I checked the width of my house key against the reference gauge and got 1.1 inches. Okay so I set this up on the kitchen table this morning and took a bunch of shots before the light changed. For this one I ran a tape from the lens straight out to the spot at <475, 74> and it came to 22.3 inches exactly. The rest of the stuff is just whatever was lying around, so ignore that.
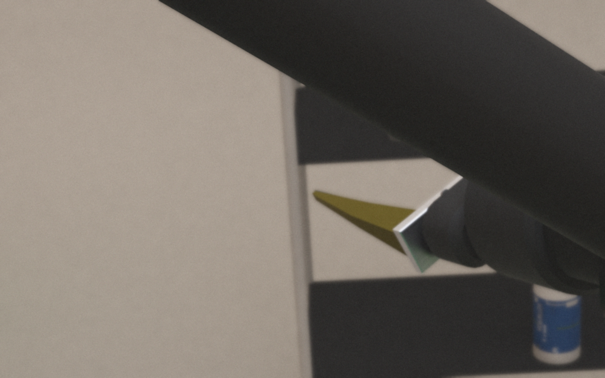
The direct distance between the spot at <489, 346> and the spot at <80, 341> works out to 54.3 inches.
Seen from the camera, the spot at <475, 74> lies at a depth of 22.3 inches.
